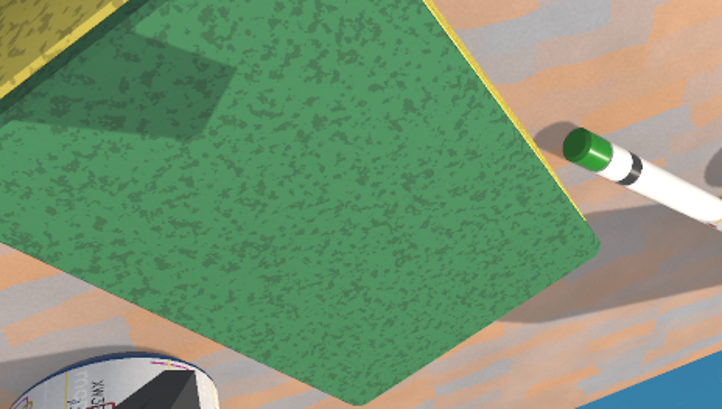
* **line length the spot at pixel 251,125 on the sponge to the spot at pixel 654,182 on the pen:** 5in
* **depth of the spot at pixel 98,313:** 7in
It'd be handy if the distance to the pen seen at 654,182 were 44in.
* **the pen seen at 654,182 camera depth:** 8in
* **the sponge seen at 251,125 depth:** 4in
